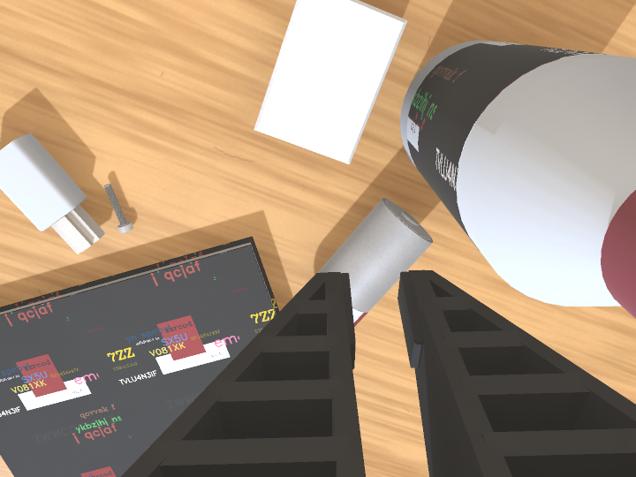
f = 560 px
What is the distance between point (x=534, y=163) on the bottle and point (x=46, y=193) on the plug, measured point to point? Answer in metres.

About 0.172 m.

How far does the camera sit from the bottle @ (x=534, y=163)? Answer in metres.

About 0.109 m.

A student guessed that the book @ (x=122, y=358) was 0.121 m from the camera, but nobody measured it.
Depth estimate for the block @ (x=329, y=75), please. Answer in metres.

About 0.181 m.

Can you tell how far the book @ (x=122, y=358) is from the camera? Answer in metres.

About 0.238 m.

